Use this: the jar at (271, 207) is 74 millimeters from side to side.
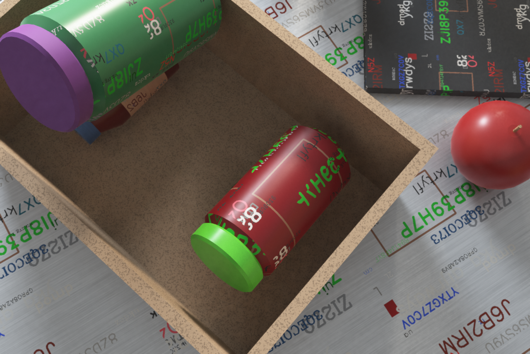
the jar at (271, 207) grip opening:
74 millimeters
